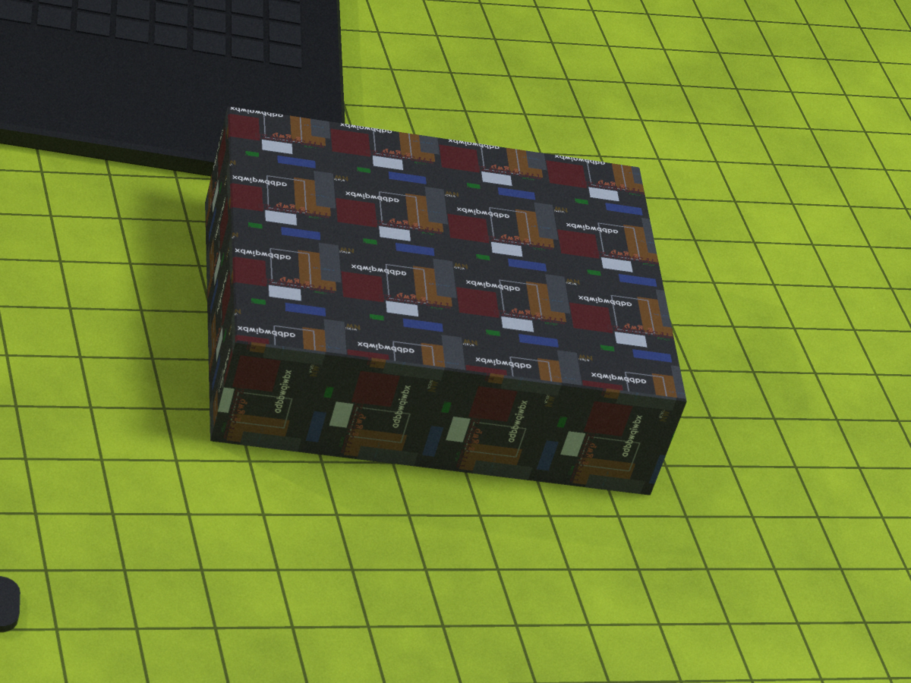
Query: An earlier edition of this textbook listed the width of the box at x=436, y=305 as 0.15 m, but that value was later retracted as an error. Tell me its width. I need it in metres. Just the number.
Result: 0.21
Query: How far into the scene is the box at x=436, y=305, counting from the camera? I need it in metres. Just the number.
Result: 1.27
